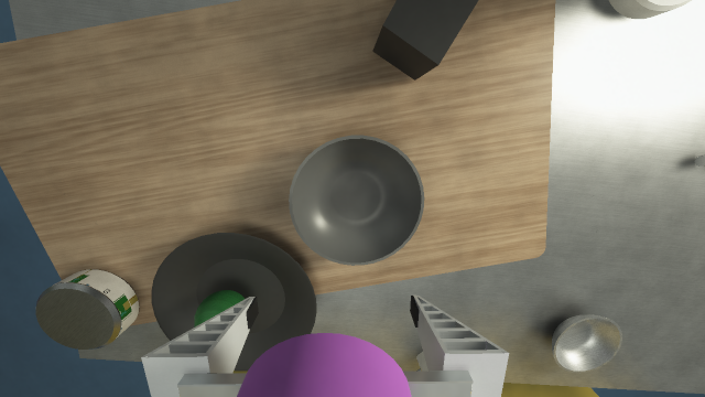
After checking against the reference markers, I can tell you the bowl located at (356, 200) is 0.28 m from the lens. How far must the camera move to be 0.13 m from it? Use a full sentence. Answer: That would be 0.15 m.
